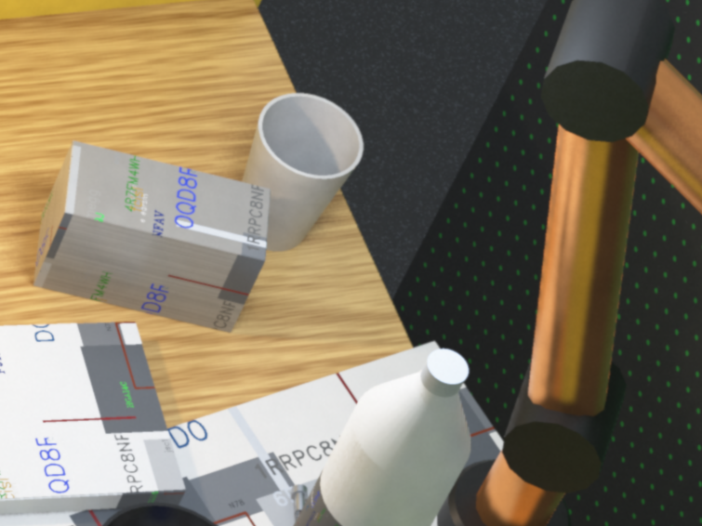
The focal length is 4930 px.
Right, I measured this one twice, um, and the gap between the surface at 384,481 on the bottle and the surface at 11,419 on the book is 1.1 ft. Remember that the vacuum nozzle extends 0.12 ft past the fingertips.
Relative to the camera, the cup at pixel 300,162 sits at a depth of 12.6 ft.
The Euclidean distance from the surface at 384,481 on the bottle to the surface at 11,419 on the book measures 1.1 ft.
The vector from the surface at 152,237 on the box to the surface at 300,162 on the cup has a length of 0.7 ft.
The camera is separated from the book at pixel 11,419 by 11.9 ft.
